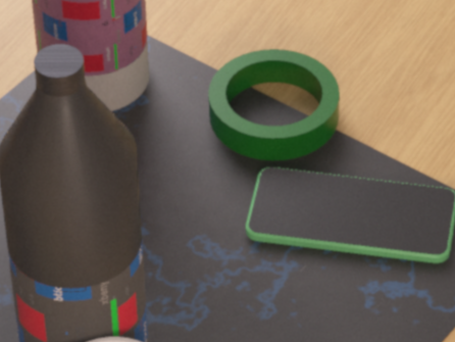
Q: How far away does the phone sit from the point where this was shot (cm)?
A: Roughly 172 centimetres from the viewpoint.
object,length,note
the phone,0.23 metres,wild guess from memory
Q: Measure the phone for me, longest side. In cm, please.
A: around 15 centimetres
